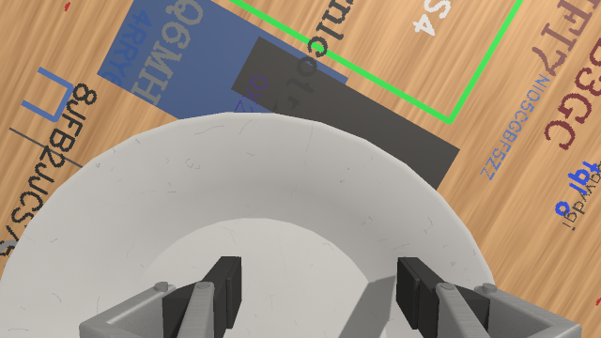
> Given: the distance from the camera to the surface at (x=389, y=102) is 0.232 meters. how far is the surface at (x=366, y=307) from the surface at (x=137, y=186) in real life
roughly 0.179 meters
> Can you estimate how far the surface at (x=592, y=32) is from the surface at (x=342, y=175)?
roughly 0.203 meters
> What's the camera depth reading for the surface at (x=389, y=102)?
0.232 meters
